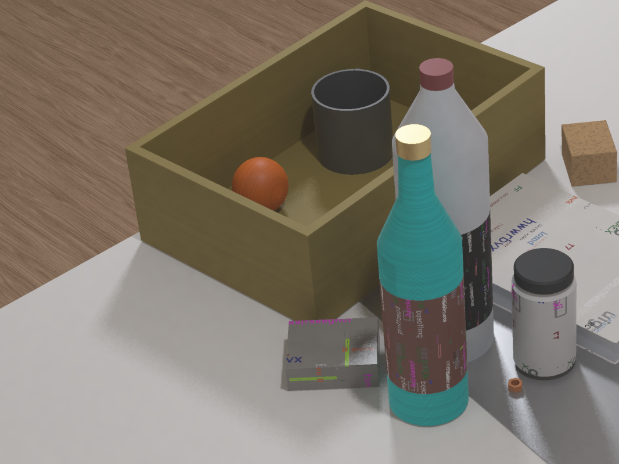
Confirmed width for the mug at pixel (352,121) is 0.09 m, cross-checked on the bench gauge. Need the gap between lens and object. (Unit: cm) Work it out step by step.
Physical size ≈ 9.0 cm (from the question)
Edge pixels: (314, 125), (391, 118)
Size in pixels = √((391 − 314)² + (125 − 118)²) = 77 px
Focal length ≈ 1790 px
Distance = focal length × physical size ÷ size in pixels = 1790 × 9.0 ÷ 77 = 209.2 cm
